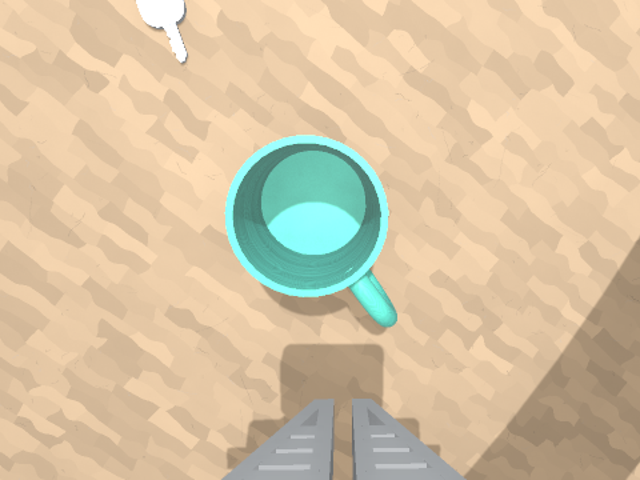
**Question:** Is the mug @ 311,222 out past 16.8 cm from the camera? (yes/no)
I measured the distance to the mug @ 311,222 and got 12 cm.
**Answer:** No

